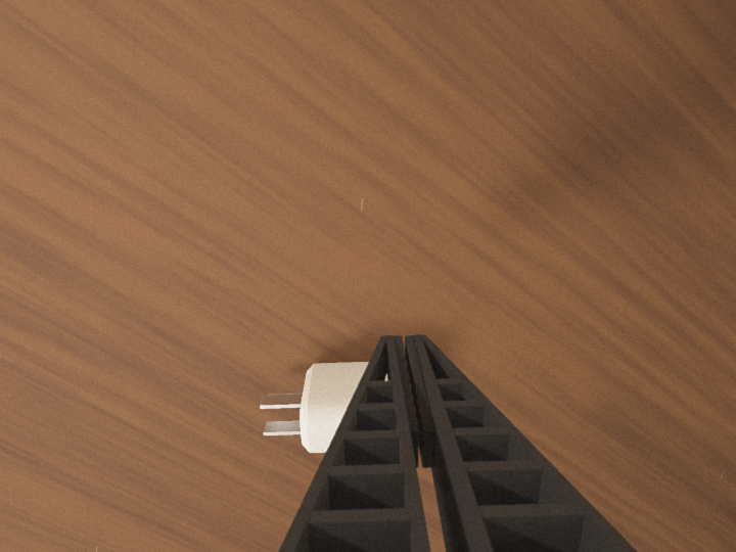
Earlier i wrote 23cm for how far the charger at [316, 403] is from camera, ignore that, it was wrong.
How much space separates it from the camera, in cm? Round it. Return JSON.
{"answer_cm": 16}
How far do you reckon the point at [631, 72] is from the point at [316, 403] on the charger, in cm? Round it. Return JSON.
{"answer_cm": 16}
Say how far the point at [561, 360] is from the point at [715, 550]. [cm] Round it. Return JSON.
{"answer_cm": 16}
